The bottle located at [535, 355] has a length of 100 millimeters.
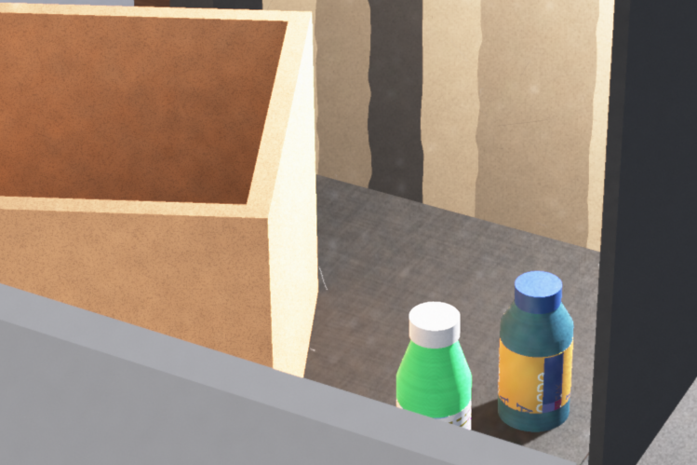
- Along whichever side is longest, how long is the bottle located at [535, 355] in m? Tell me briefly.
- The overall length of the bottle located at [535, 355] works out to 0.1 metres.
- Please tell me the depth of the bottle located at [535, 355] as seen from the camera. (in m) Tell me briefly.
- The z-distance from the camera to the bottle located at [535, 355] is 1.46 metres.
